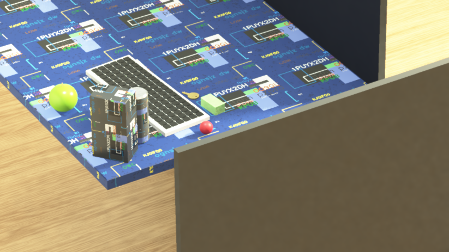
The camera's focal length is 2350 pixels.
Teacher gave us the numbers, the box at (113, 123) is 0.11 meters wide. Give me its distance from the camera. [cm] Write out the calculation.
Physical size = 11.0 cm (your figure)
Edge pixels: (91, 124), (136, 122)
Size in the image = sqrt((136 - 91)^2 + (124 - 122)^2) = 45 px
Depth = focal length * physical size / size in the image = 2350 * 11.0 / 45 = 574.4 cm
